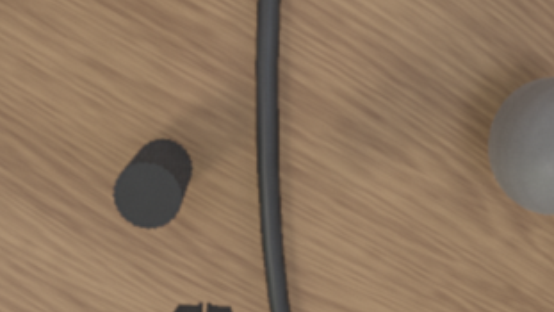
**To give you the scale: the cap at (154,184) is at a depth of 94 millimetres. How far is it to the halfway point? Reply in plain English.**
That comes to 47 millimetres.

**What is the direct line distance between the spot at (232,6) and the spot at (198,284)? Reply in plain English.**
Measured in 3D, the distance from the spot at (232,6) to the spot at (198,284) is 64 millimetres.

